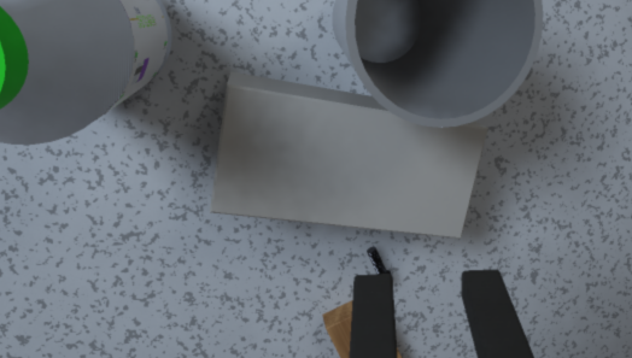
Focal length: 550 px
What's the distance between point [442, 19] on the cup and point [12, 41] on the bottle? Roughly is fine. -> ~18 cm
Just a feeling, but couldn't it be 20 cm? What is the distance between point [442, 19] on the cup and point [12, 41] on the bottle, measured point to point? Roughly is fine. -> ~18 cm
